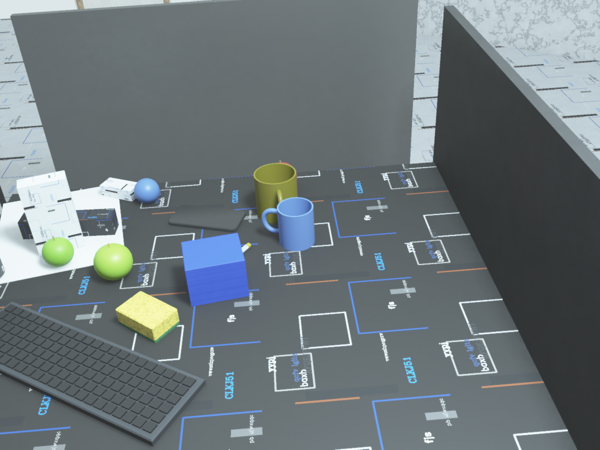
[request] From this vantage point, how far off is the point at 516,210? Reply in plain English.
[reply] Its depth is about 105.3 cm.
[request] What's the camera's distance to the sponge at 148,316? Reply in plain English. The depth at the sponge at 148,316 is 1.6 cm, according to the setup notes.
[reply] That 1.6 cm doesn't fit this picture. I'd estimate 111.2 cm.
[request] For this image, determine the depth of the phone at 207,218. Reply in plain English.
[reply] Looks like 140.8 cm.
